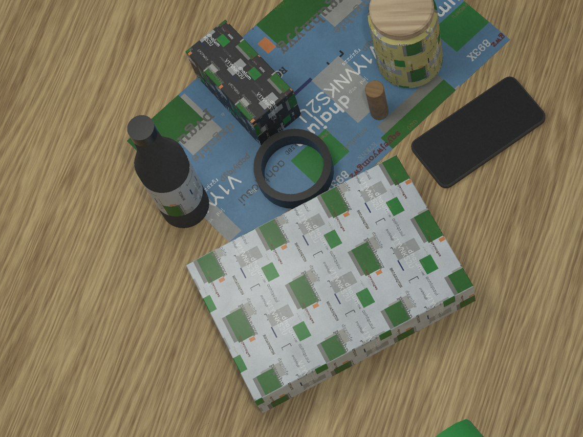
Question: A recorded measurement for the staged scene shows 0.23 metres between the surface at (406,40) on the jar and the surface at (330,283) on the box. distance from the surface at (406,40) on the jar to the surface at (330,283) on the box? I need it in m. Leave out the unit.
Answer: 0.23

